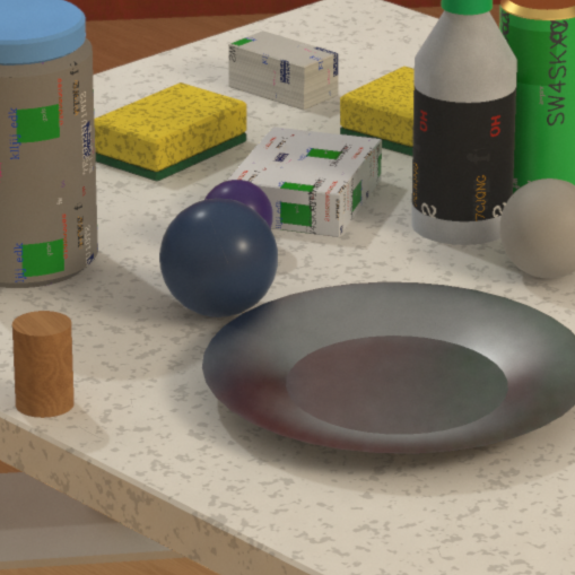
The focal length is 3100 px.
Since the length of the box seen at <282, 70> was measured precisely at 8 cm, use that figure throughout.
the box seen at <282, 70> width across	4 cm.
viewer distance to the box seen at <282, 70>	212 cm.
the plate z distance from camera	175 cm.
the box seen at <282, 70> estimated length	8 cm.
